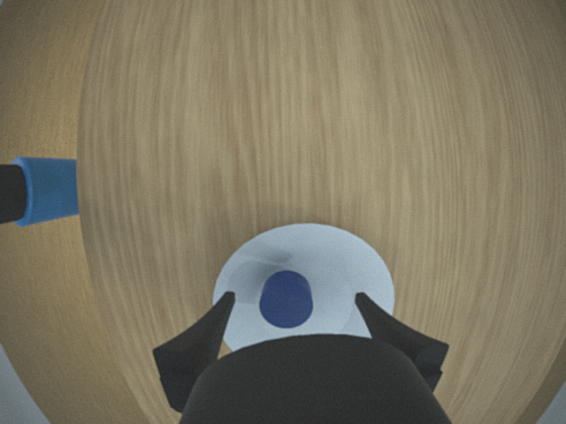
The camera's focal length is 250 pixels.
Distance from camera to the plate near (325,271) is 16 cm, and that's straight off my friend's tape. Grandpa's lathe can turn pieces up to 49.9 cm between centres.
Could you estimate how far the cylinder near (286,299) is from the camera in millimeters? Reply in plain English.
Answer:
The depth is 142 mm.
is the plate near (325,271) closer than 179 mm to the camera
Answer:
Yes
